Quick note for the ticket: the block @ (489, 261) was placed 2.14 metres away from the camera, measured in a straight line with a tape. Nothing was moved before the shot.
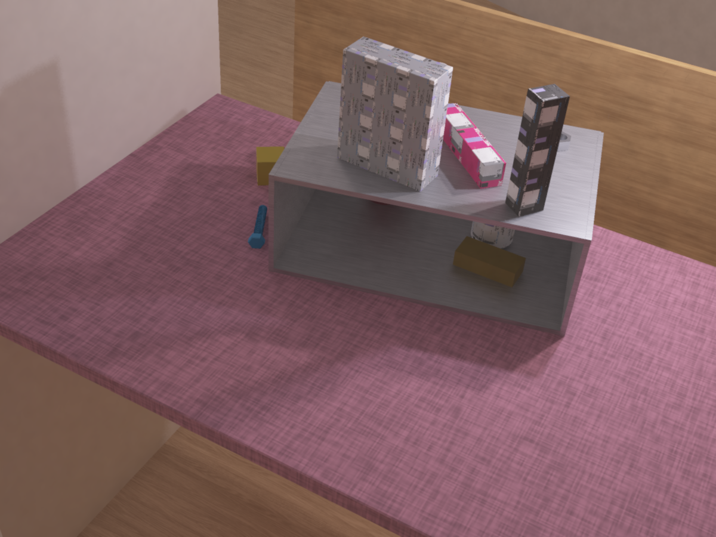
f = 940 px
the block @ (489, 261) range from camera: 2.14 metres
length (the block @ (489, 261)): 0.16 metres
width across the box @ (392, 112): 0.22 metres
